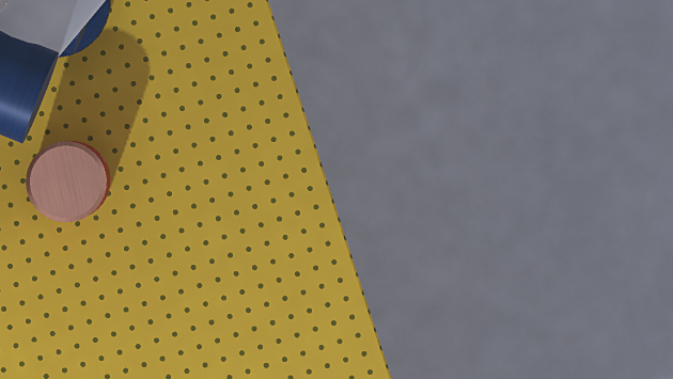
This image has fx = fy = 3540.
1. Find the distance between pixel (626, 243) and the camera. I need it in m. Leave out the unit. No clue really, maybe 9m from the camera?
4.3
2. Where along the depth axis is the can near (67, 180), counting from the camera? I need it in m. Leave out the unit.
3.22
